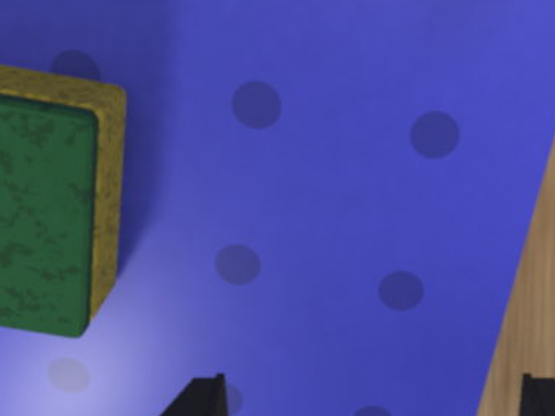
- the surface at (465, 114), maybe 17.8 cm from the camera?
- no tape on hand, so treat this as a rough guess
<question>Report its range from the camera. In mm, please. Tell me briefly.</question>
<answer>Estimated at 196 millimetres.</answer>
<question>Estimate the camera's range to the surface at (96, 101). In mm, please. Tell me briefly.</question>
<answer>Approximately 188 millimetres.</answer>
